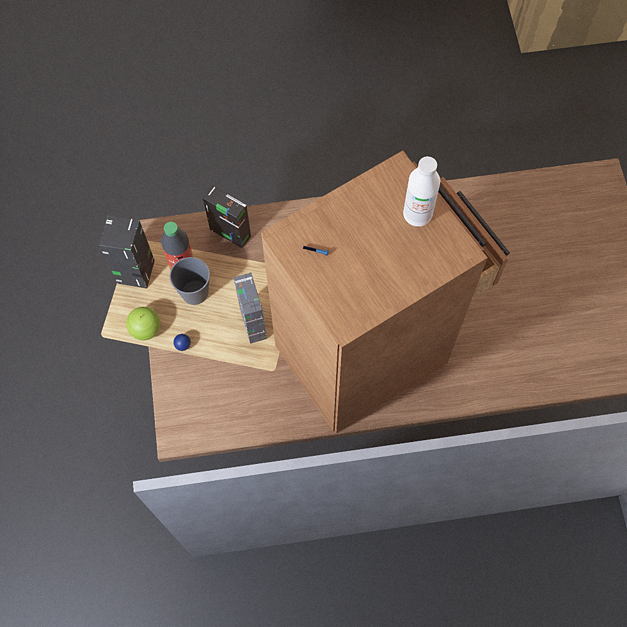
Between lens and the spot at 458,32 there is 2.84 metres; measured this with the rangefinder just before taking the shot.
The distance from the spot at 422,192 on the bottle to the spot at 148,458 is 1.26 metres.
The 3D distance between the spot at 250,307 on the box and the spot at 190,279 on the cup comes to 0.23 metres.
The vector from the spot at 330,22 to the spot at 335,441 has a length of 1.28 metres.
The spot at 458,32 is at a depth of 2.84 metres.
